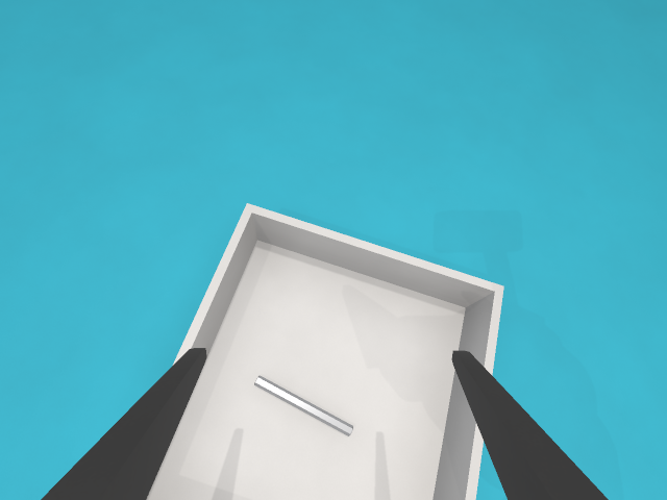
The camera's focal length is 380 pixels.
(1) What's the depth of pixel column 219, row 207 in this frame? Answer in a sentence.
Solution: The z-distance from the camera to pixel column 219, row 207 is 28.6 cm.
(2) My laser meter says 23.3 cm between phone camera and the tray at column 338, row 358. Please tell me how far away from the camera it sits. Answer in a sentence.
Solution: The distance from the camera to the tray at column 338, row 358 is 23.3 cm.
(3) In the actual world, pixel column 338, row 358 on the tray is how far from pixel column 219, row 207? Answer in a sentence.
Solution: In the real scene, pixel column 338, row 358 on the tray and pixel column 219, row 207 are separated by 13 cm, point to point.
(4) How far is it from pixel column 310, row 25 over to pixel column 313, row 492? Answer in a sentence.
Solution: Pixel column 310, row 25 and pixel column 313, row 492 are 35.6 cm apart.
